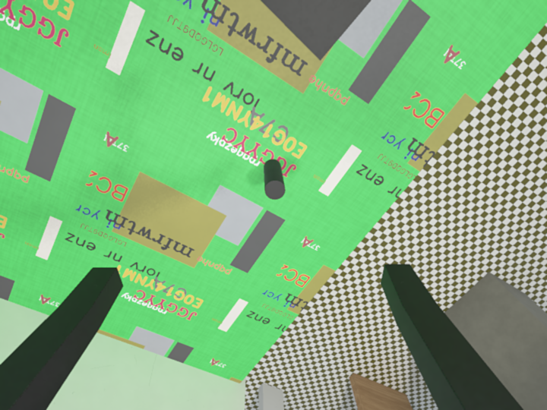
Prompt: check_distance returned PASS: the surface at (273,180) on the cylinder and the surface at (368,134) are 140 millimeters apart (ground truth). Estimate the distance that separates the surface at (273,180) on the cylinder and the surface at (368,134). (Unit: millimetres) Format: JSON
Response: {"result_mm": 140}

